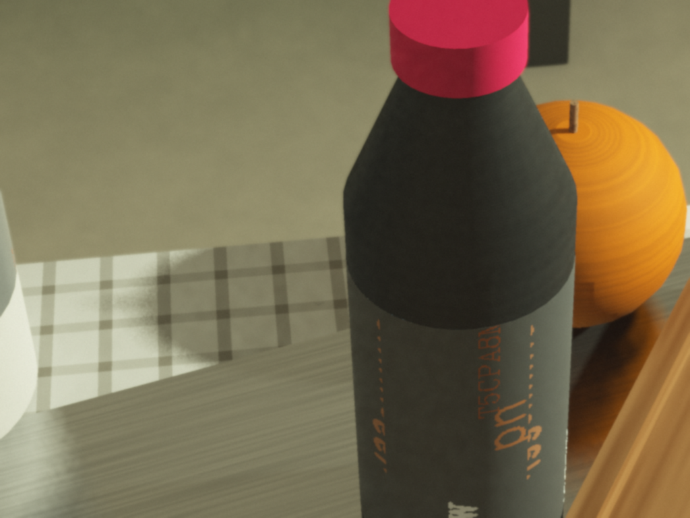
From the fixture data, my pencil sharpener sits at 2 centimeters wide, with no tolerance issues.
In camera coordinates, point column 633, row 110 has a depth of 206.3 centimeters.
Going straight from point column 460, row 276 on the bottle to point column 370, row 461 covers 8 centimeters.
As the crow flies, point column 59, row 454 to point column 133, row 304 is 6.4 centimeters.
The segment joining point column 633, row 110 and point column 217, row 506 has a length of 156.9 centimeters.
